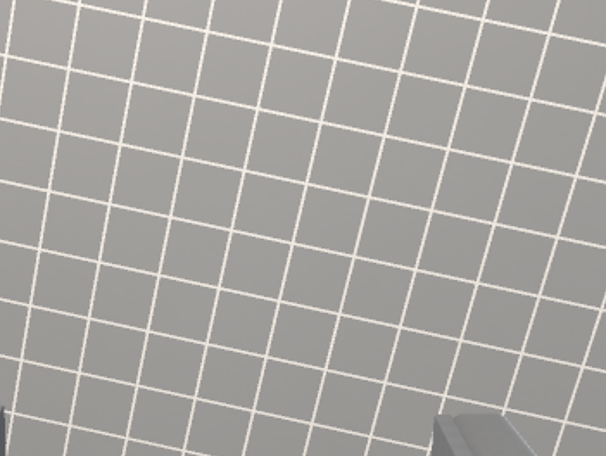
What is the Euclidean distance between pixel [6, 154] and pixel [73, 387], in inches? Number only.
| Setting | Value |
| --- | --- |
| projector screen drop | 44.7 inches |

1.5

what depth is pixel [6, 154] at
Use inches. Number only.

4.4

